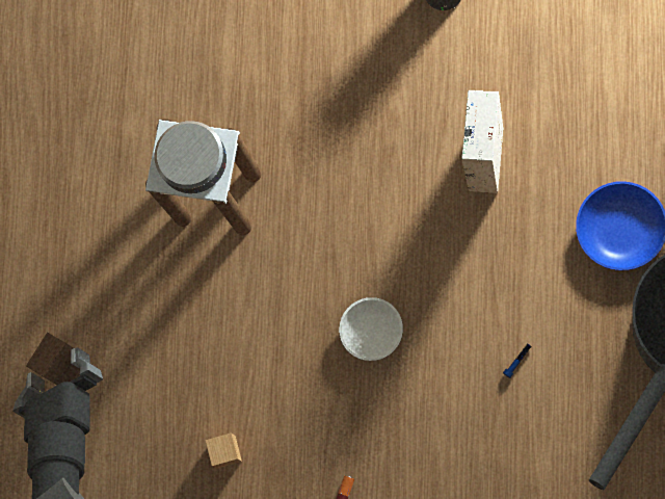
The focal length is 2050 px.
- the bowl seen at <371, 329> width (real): 0.08m
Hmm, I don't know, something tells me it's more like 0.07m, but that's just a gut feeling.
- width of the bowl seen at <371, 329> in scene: 0.08m
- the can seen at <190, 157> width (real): 0.09m
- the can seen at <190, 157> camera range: 2.49m
